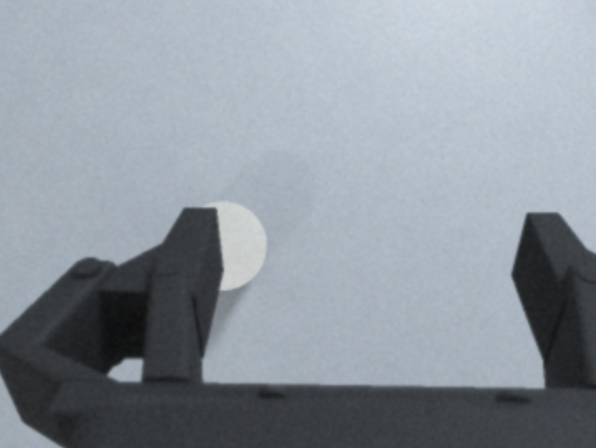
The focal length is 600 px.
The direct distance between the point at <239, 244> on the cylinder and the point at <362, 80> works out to 5.1 inches.
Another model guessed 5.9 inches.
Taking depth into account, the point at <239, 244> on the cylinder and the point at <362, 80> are 5.1 inches apart.
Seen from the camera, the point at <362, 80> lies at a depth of 14.2 inches.
